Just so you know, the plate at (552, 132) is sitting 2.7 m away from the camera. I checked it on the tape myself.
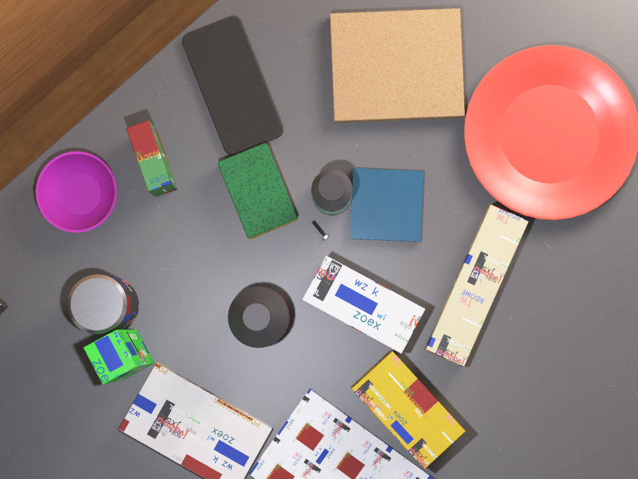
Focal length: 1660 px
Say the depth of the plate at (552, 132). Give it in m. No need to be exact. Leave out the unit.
2.7
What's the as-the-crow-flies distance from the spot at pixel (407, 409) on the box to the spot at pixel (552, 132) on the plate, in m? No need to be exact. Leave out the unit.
0.5
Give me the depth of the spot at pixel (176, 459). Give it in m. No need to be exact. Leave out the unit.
2.6
